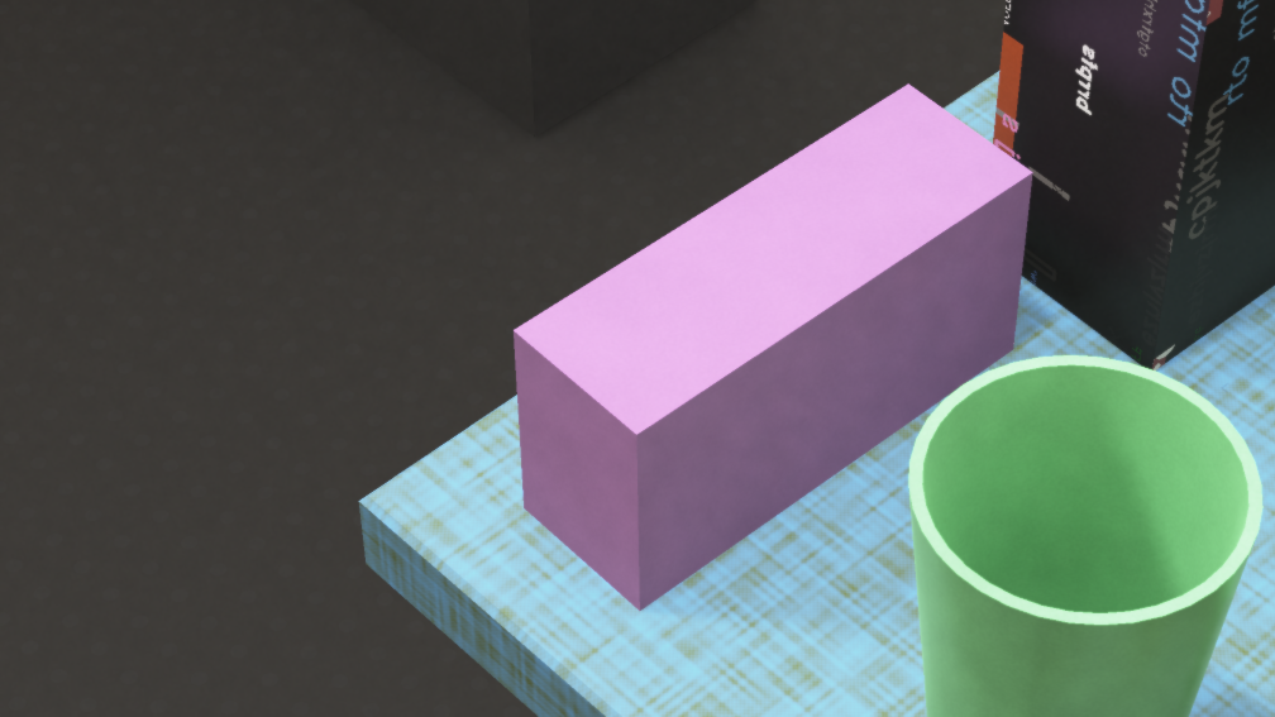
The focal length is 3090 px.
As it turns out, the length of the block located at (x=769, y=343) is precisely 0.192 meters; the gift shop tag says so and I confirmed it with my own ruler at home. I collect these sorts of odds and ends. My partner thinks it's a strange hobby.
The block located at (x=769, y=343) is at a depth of 0.93 meters.
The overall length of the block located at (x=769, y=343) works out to 0.192 meters.
